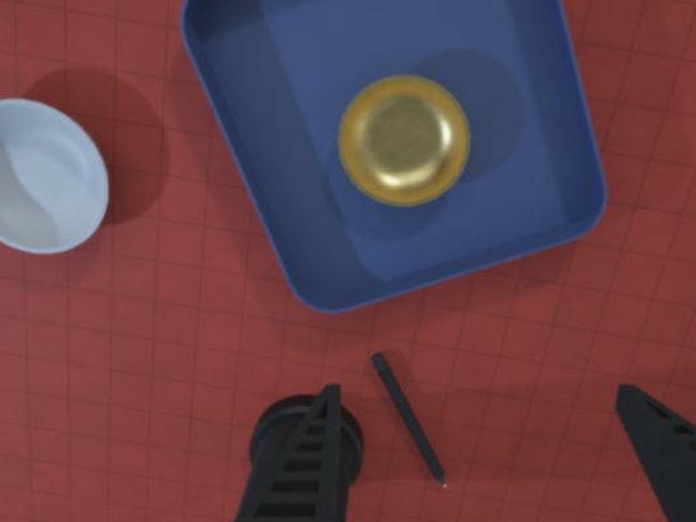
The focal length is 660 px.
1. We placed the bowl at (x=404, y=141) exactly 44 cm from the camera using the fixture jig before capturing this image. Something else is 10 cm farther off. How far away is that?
54 cm
